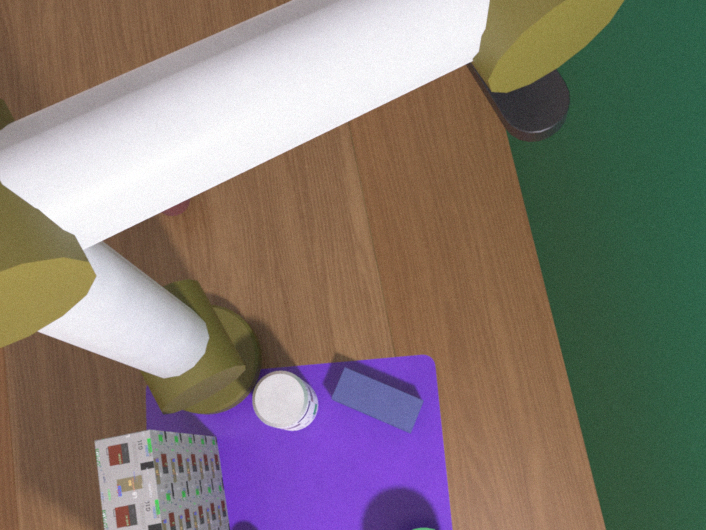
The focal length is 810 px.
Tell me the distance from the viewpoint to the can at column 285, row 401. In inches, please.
Estimated at 37.4 in.

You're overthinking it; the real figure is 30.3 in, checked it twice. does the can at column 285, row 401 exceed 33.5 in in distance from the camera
No

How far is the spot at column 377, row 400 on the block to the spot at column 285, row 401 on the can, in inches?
I get 4.3 in.

